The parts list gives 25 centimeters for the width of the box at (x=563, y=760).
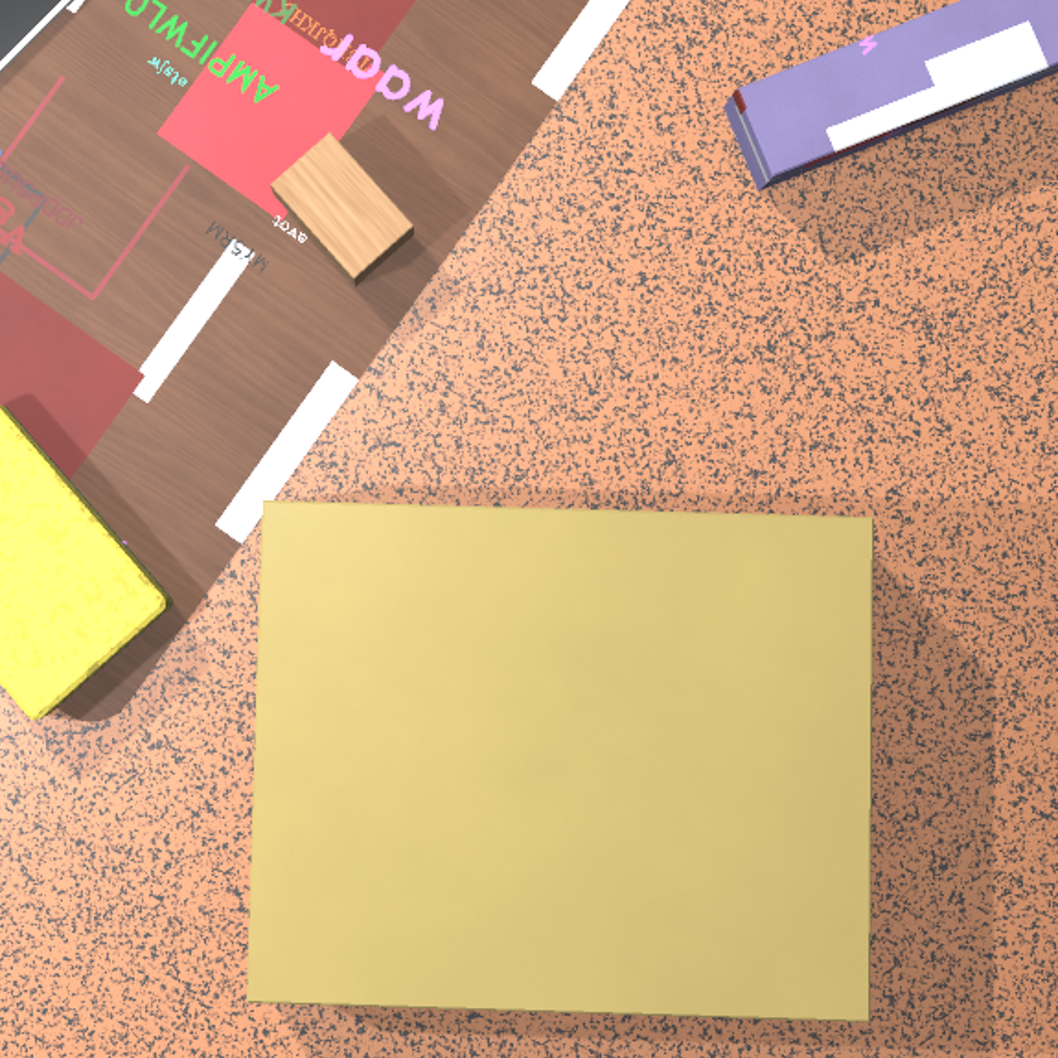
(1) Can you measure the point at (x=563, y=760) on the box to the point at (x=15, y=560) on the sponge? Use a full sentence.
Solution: Going straight from the point at (x=563, y=760) on the box to the point at (x=15, y=560) on the sponge covers 25.1 centimeters.
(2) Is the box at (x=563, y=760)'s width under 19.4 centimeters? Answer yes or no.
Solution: no
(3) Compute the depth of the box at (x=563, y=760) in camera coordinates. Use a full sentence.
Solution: The z-distance from the camera to the box at (x=563, y=760) is 115.5 centimeters.
